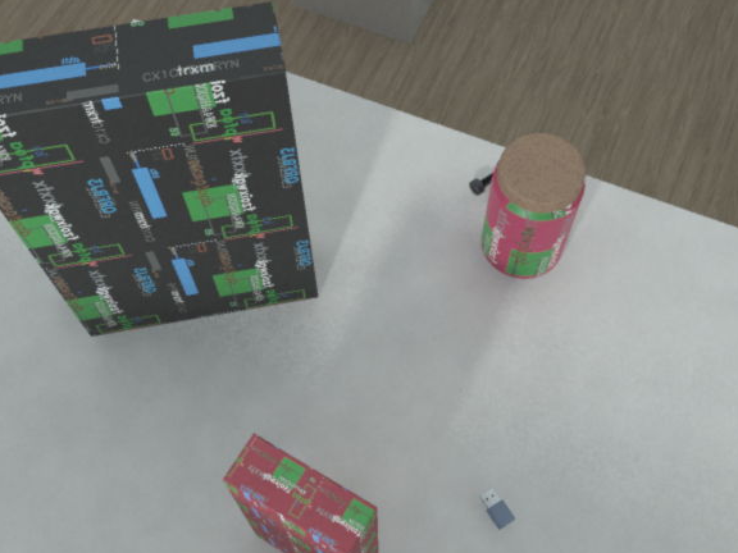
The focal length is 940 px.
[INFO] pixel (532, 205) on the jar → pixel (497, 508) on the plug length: 24 centimetres.
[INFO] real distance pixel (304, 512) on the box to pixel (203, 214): 23 centimetres.
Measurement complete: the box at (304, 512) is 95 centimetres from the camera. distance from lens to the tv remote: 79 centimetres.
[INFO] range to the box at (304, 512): 95 centimetres.
